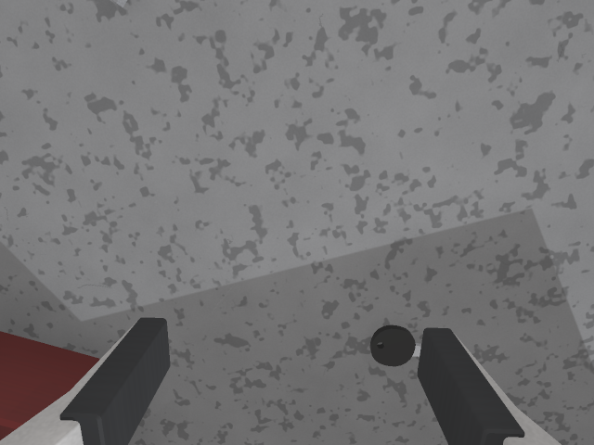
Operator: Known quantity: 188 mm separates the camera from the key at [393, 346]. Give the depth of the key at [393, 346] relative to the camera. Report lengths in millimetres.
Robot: 188
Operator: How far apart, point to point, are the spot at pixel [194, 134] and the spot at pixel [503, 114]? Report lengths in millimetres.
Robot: 140
